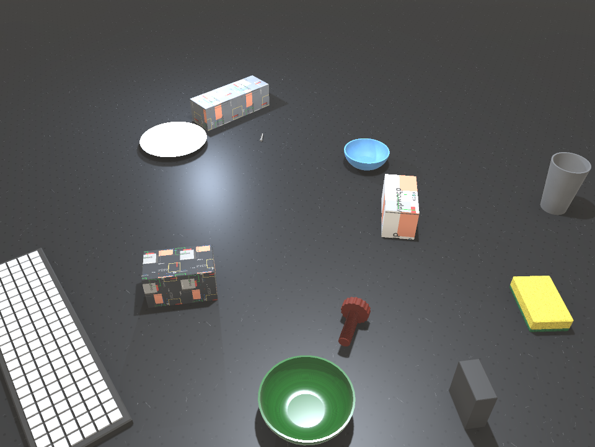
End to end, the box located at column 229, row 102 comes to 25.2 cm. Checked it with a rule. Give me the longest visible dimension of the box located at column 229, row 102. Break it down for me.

Actual size ≈ 25.2 cm (as stated)
Answer: 25.2 cm
